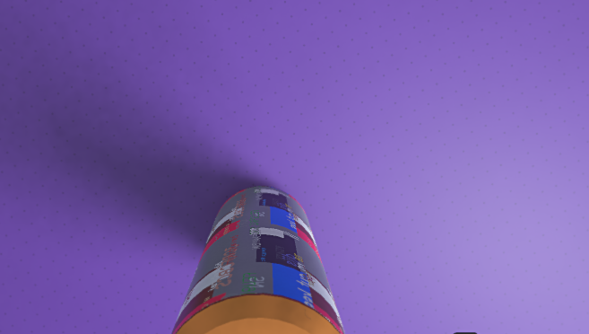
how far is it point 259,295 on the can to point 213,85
about 14cm
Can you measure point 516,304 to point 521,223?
about 5cm
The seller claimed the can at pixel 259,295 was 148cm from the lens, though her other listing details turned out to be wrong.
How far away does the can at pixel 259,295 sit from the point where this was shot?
about 11cm
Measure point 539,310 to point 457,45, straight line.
about 16cm
